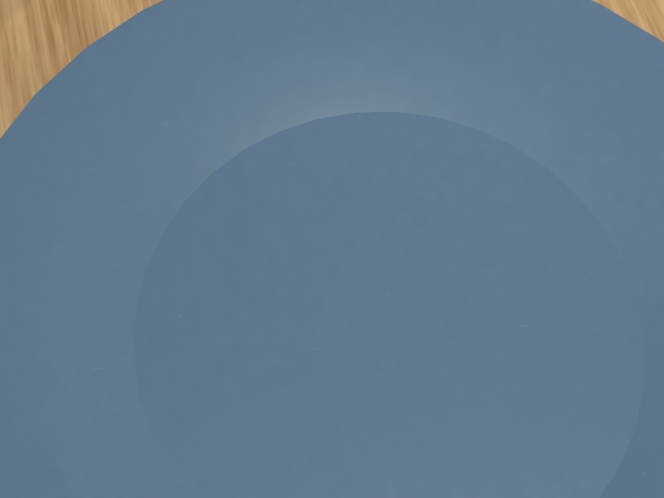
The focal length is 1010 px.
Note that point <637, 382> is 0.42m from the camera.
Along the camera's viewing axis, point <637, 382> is 0.42m out.
